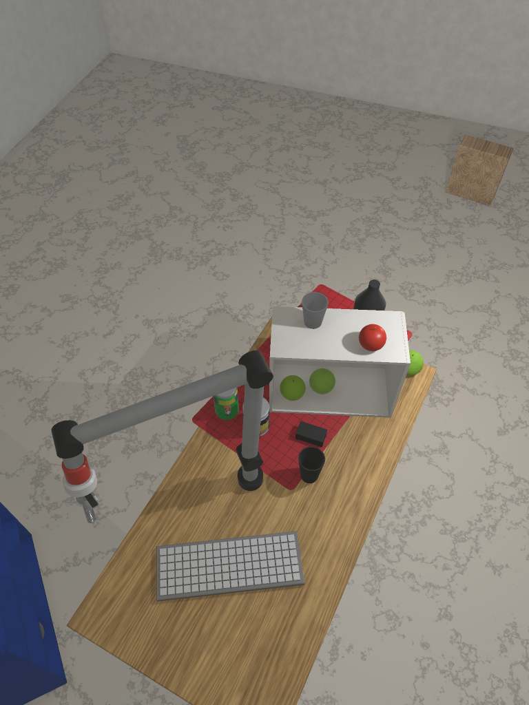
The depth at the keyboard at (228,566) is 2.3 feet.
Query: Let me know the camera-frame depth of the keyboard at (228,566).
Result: 2.3 feet.
